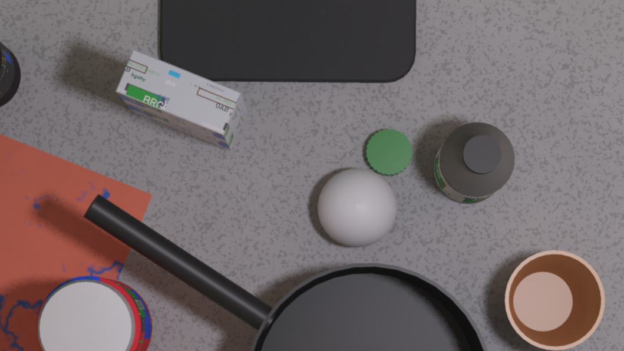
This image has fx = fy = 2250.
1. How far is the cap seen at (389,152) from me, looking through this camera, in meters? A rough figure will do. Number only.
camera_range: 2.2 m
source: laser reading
2.2
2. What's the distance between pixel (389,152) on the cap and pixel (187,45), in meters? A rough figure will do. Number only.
0.2
